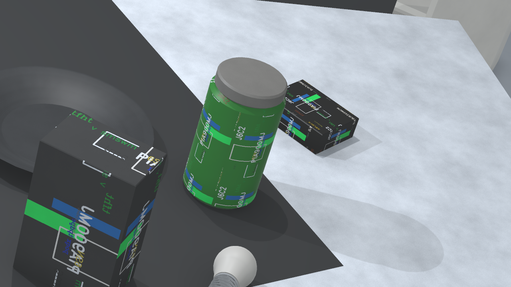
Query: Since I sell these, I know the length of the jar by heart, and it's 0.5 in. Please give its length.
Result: About 0.5 ft, going by the photo. Is 0.5 in a typo?
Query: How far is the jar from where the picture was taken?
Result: 4.5 ft
